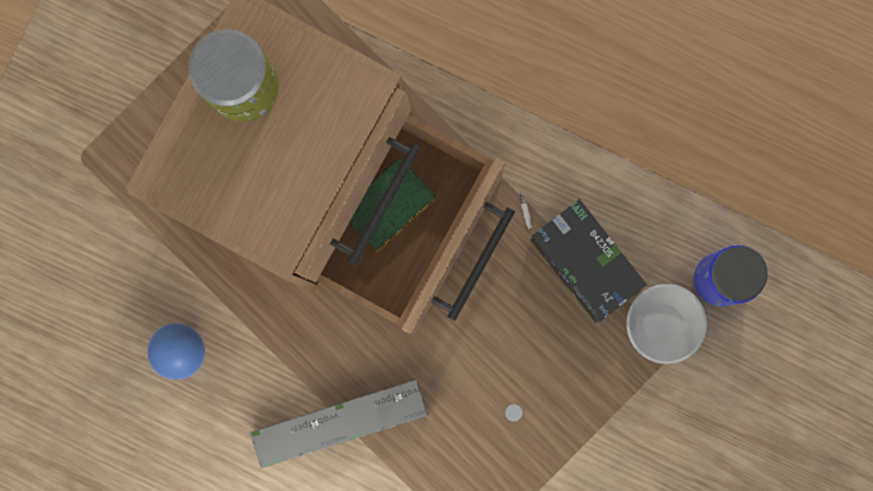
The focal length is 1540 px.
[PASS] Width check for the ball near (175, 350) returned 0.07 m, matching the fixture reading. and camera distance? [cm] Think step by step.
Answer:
Physical size = 7.0 cm (given)
Opposite edges: (155, 371), (195, 331)
Apparent size = √((195 − 155)² + (371 − 331)²) = 57 px
Depth = focal length × physical size / apparent size = 1540 × 7.0 / 57 = 189.1 cm
